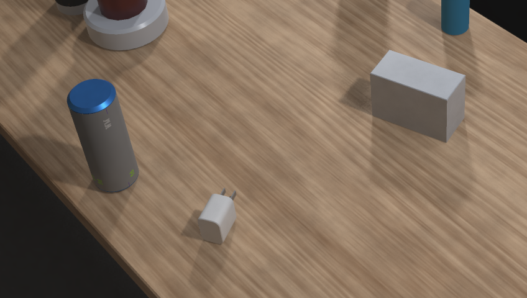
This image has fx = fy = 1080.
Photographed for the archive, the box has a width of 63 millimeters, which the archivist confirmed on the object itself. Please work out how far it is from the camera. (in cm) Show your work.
Physical size: about 6.3 cm, as given
Opposite edges: (406, 127), (428, 63)
Size in pixels = sqrt((428 - 406)^2 + (127 - 63)^2) = 68 px
Depth = focal length * physical size / size in pixels = 1080 * 6.3 / 68 = 100.1 cm
